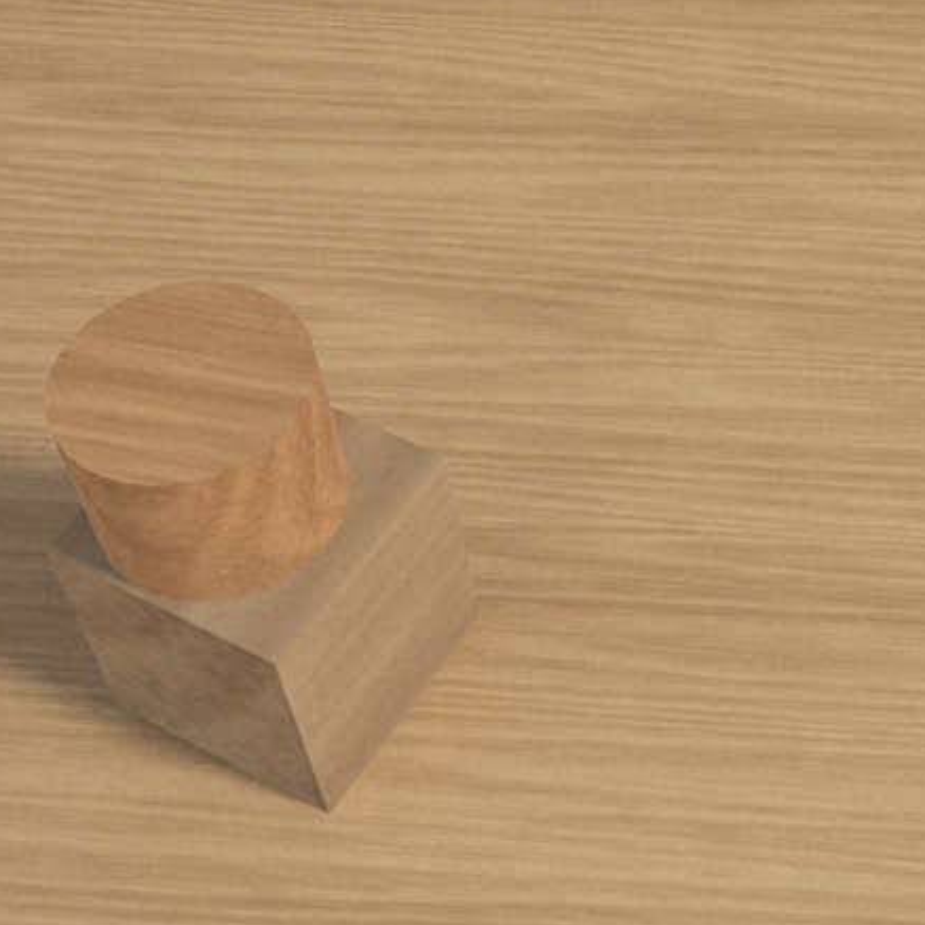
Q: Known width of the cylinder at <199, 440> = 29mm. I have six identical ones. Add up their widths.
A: 174mm
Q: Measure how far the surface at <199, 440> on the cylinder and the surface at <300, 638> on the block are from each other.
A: Approximately 27mm
